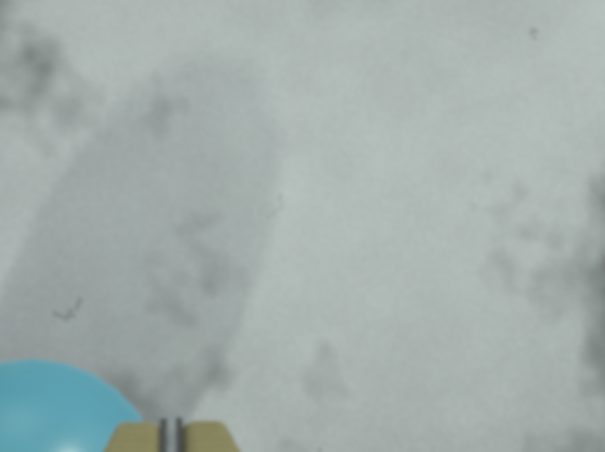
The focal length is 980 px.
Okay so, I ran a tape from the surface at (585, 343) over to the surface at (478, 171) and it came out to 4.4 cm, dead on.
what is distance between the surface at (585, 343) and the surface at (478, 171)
It's 4.4 cm, as stated.
